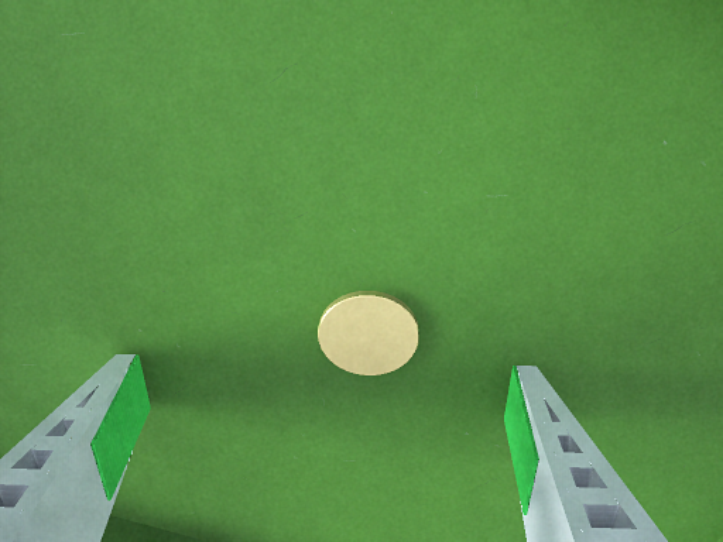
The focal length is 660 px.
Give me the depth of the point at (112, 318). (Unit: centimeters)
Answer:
About 12.8 centimeters.
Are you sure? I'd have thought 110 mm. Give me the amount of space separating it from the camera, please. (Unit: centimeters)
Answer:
Approximately 12.8 centimeters.
